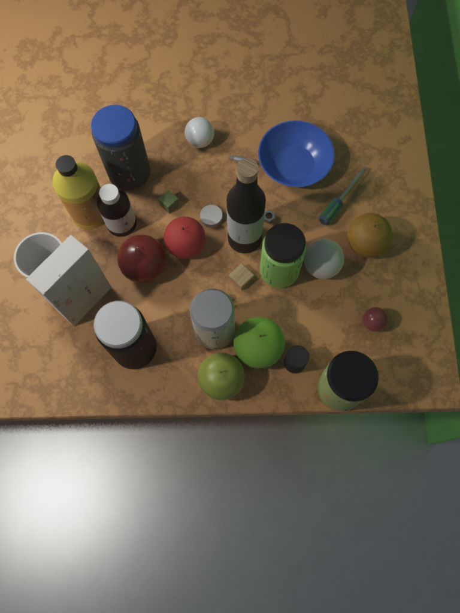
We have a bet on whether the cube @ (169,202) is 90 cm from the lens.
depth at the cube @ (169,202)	101.2 cm.
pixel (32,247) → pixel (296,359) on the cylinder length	45.7 cm.
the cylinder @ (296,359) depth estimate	90 cm.
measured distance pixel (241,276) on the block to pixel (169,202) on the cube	18.5 cm.
